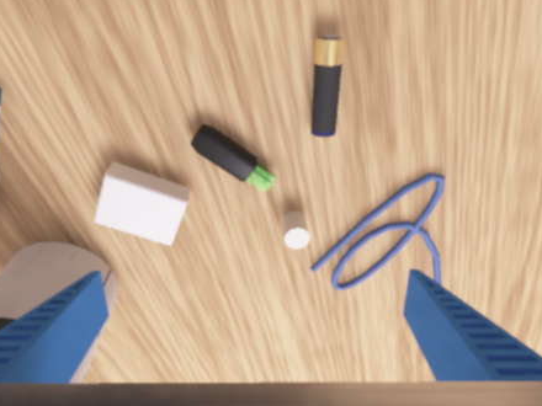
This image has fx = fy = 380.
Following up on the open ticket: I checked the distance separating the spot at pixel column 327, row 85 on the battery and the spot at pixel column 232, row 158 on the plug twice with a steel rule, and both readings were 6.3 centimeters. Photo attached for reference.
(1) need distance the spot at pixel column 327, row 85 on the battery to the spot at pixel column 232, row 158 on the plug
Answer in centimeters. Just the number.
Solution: 6.3
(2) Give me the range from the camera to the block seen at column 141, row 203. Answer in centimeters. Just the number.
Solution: 22.1
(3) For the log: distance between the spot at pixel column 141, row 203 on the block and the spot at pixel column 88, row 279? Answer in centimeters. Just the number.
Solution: 10.9
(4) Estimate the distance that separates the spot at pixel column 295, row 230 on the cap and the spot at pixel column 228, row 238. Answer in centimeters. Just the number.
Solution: 5.1
